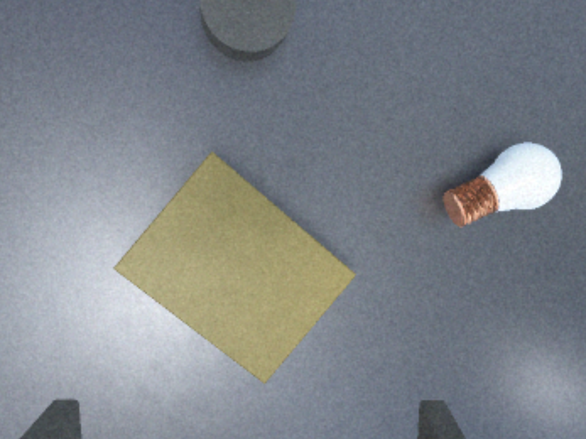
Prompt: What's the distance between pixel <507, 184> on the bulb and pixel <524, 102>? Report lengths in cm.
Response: 7.3 cm

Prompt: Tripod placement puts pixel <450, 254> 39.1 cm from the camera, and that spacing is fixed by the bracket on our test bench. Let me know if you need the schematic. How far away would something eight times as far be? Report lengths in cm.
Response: 312.8 cm

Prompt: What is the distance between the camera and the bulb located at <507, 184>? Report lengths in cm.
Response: 35.5 cm

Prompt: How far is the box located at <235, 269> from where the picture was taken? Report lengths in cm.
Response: 34.9 cm

